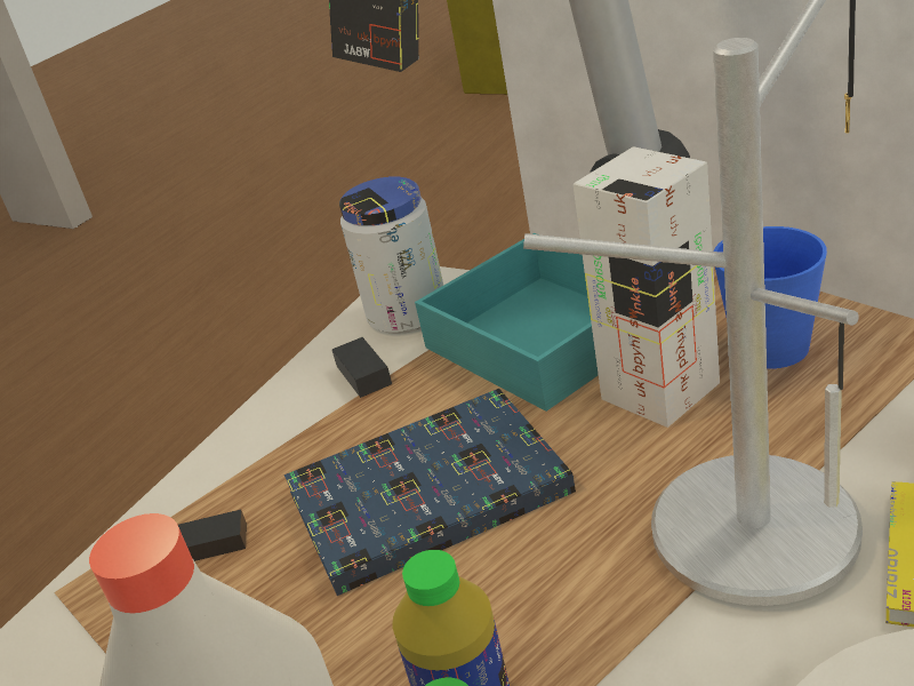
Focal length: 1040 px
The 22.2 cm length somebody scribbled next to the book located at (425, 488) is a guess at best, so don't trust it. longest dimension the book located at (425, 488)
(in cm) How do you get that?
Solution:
Depth ≈ 79.8 cm
Edges: (310, 535), (539, 435)
Span in pixels = √((539 − 310)² + (535 − 435)²) = 250 px
True span = depth × span in pixels / focal length = 79.8 × 250 / 1040 = 19.2 cm
